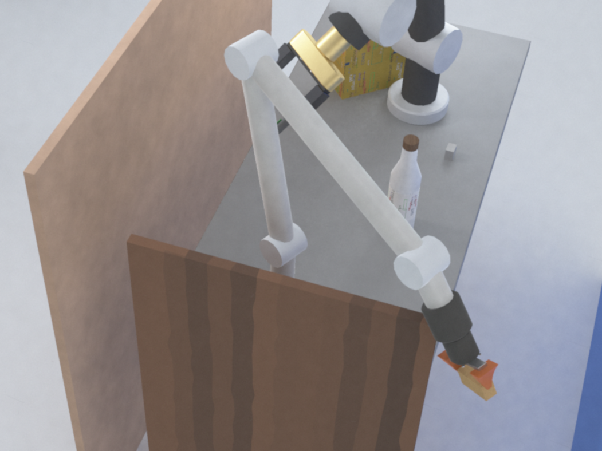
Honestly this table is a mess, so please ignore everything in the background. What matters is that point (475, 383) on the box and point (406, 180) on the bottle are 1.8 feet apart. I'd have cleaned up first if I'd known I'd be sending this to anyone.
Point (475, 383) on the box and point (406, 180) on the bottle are 1.8 feet apart.
